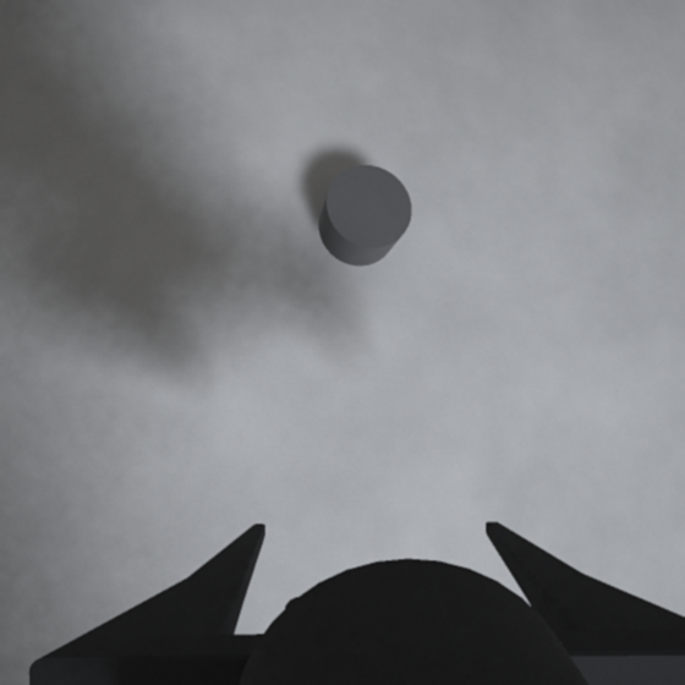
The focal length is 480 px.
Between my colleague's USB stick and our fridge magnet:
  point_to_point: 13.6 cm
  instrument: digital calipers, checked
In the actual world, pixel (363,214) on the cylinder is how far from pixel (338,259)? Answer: 3 cm.
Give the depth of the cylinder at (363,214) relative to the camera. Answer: 21.3 cm.
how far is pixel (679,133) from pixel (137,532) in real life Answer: 36 cm.
